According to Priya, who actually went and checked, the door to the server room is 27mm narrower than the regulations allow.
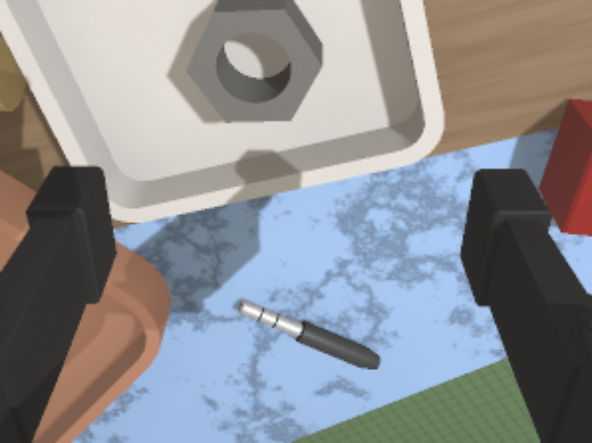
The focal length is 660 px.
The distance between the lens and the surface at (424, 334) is 308mm.
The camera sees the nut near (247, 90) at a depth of 222mm.
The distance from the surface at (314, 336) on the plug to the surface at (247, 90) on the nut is 125mm.
